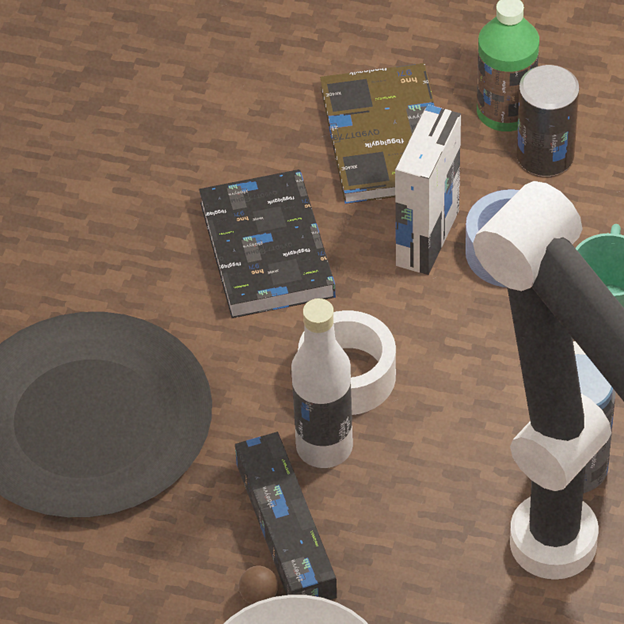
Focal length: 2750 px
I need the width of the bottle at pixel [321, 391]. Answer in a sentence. For the bottle at pixel [321, 391], the width is 6 cm.
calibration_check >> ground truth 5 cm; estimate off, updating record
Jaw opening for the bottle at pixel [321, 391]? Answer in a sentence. The bottle at pixel [321, 391] measures 5 cm across.
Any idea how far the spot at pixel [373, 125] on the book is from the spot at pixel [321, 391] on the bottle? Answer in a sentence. From the spot at pixel [373, 125] on the book to the spot at pixel [321, 391] on the bottle it is 41 cm.
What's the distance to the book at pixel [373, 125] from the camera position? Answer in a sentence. Relative to the camera, the book at pixel [373, 125] sits at a depth of 269 cm.
